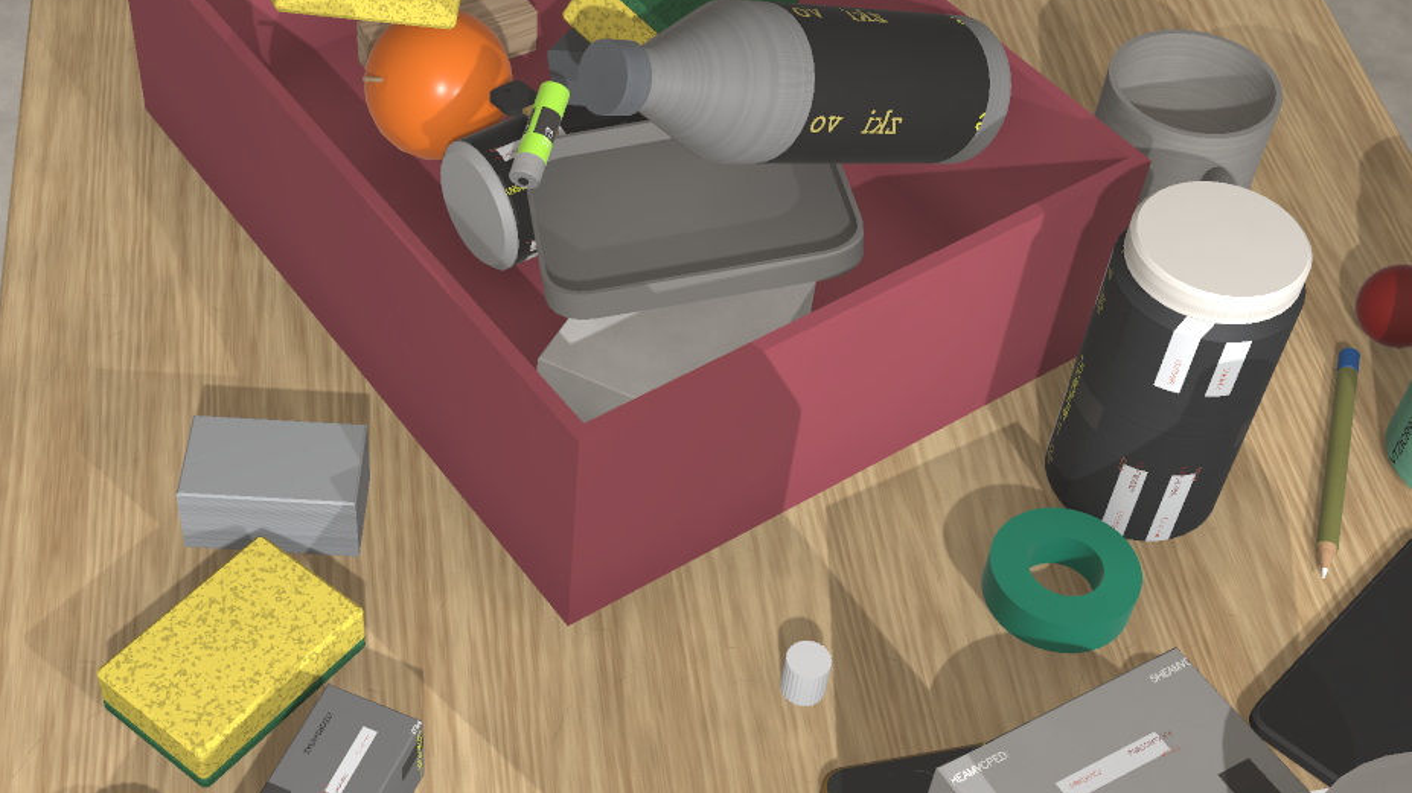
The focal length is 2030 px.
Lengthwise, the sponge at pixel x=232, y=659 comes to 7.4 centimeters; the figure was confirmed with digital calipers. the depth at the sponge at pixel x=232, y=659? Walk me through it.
True size ≈ 7.4 cm (from the question)
Opposite edges: (144, 737), (319, 578)
Size in pixels = √((319 - 144)² + (737 - 578)²) = 236 px
Distance from the camera = focal length · true size / size in pixels = 2030 · 7.4 / 236 = 63.7 cm
